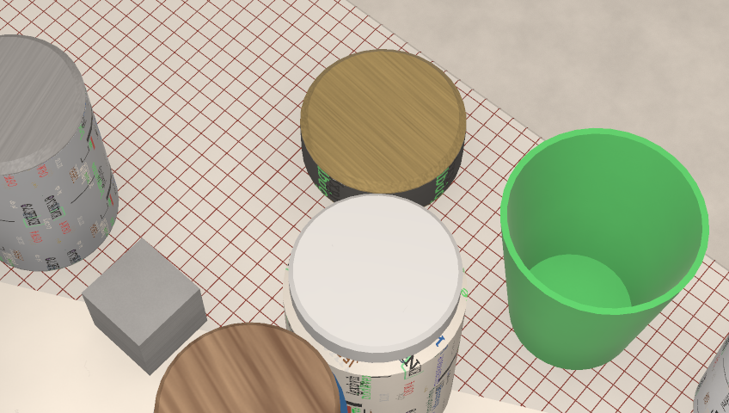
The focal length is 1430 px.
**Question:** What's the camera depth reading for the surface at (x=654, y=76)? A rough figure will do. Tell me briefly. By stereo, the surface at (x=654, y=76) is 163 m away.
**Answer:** I think there's been a mix-up: it looks like 163cm, not 163 m.

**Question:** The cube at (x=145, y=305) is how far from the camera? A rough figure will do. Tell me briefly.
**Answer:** The depth is 67cm.

